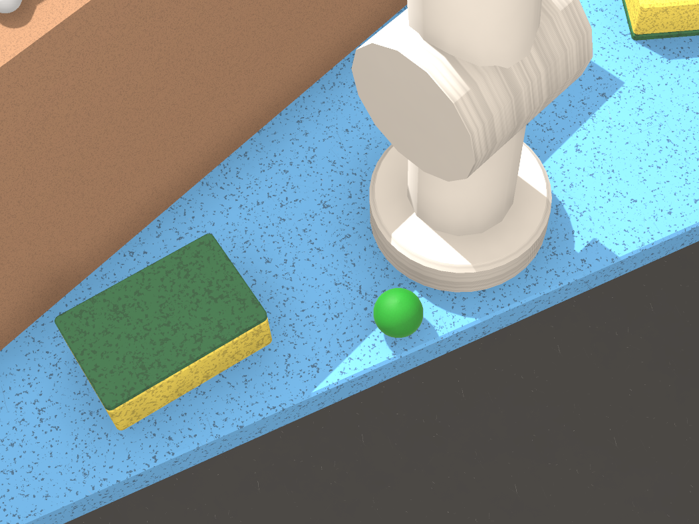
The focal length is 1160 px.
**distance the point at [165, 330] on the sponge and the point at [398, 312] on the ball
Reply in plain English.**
It's about 148 millimetres.

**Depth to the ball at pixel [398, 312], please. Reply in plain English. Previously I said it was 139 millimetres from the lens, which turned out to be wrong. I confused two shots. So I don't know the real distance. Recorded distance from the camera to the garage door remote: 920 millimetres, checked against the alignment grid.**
Approximately 747 millimetres.

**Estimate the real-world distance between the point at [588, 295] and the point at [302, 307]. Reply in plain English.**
Close to 1112 millimetres.

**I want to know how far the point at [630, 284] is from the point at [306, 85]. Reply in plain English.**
Around 1082 millimetres, point to point.

